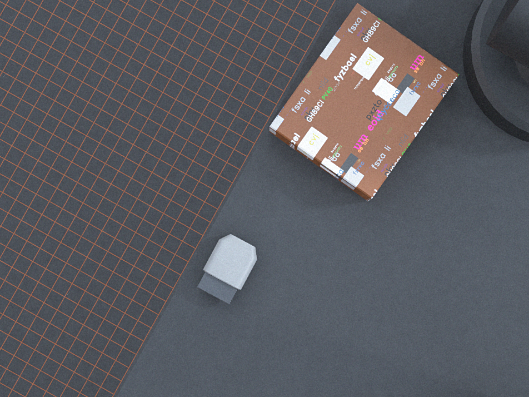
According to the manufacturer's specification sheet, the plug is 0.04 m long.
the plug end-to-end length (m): 0.04
